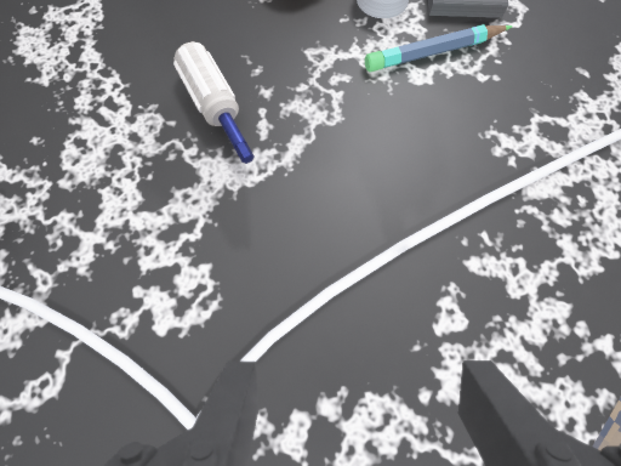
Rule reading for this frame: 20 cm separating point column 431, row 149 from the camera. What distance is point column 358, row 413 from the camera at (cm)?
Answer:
15.9 cm.
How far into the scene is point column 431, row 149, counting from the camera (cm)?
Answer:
From what you told me, 20 cm.
